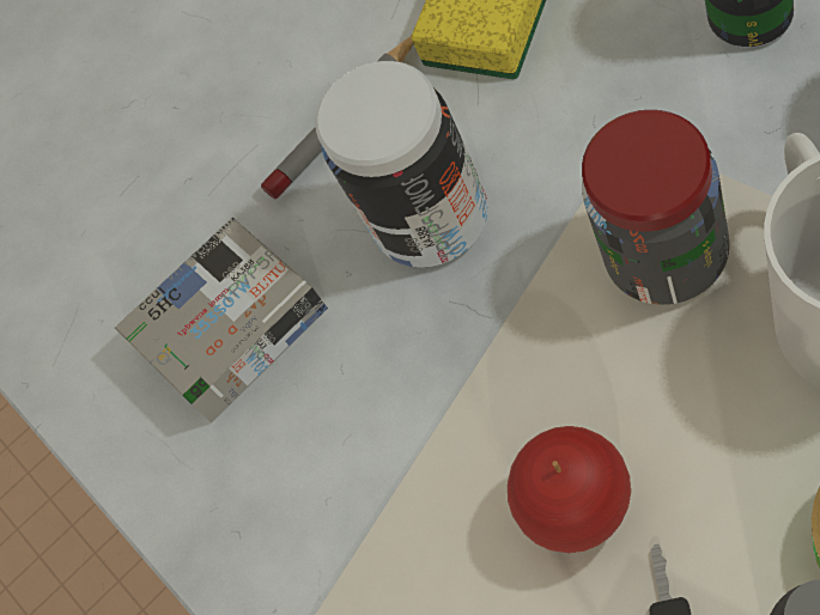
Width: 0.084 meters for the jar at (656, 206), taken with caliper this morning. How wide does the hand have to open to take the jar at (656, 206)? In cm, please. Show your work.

True size = 8.4 cm (from the question)
So the width is 8.4 cm.
